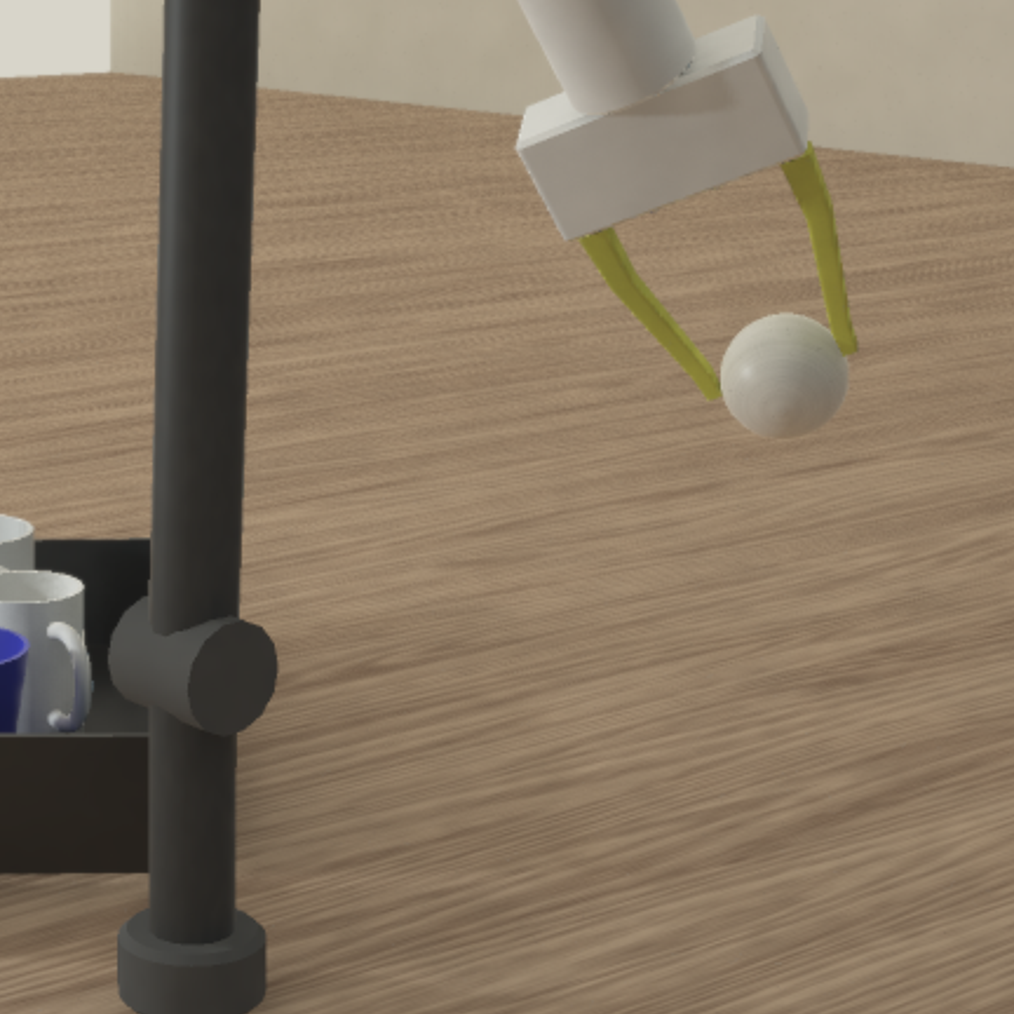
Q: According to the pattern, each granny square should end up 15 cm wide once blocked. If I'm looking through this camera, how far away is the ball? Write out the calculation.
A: Physical size ~ 6.4 cm
Opposite edges: (721, 376), (848, 376)
Apparent size = 848 - 721 = 127 px
Focal length ~ 2490 px
Distance from the camera = focal length * physical size / apparent size = 2490 * 6.4 / 127 = 125.5 cm
